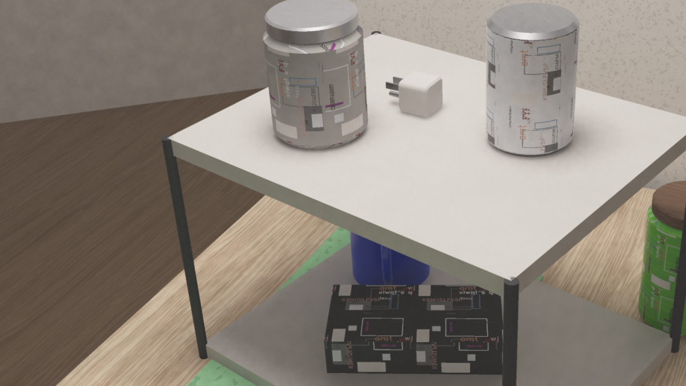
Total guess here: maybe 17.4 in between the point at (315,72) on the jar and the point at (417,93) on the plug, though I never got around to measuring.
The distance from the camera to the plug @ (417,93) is 36.4 in.
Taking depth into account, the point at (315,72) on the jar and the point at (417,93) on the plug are 4.5 in apart.
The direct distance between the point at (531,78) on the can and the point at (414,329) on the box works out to 11.4 in.
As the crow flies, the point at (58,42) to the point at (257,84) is 27.2 in.
